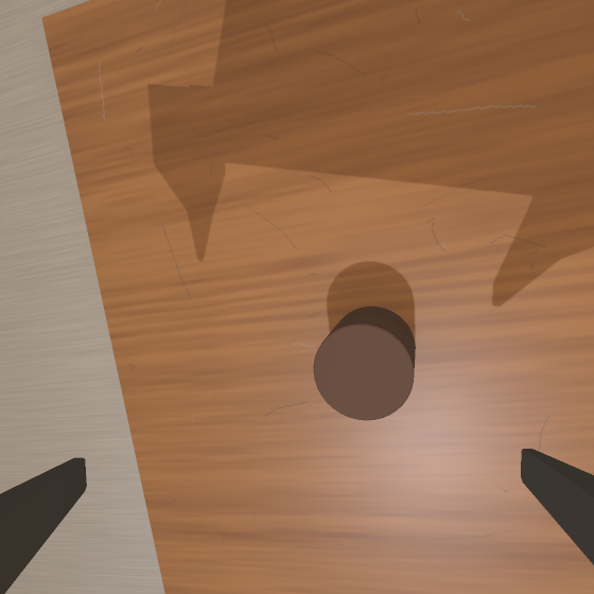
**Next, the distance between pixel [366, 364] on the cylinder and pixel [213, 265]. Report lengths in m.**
0.081

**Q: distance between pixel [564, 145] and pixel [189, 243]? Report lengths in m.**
0.145

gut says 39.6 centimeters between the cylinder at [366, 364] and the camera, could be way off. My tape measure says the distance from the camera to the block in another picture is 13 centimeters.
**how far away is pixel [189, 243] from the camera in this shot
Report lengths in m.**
0.197

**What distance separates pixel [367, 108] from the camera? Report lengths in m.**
0.17

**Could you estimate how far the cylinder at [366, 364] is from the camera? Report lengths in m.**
0.152

